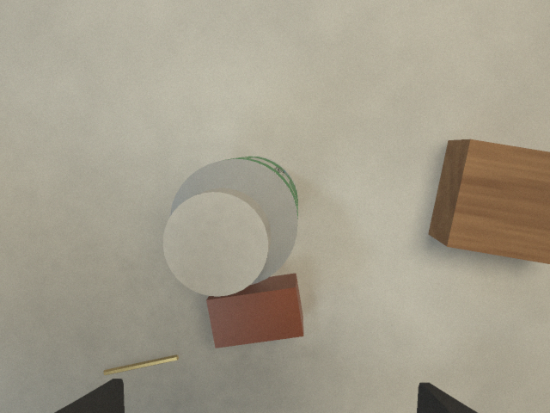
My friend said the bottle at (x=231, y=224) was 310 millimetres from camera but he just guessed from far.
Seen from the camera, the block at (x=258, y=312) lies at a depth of 221 millimetres.
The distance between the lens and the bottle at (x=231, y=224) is 126 millimetres.
